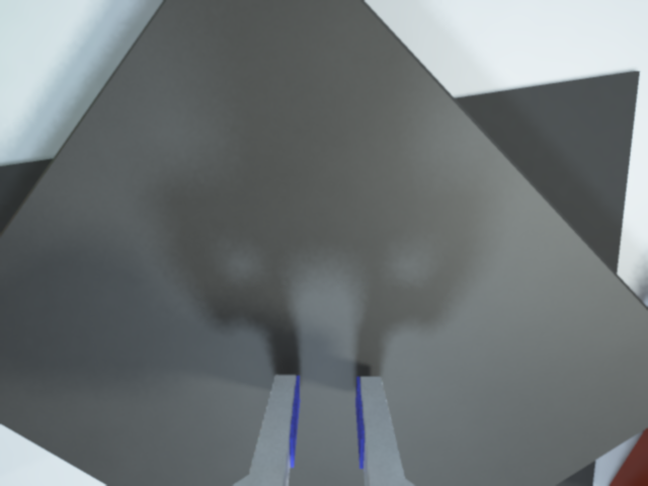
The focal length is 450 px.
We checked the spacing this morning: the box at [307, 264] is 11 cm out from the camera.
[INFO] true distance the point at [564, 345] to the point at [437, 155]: 6.3 cm.
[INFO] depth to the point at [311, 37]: 9.1 cm.
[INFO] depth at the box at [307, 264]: 11 cm.
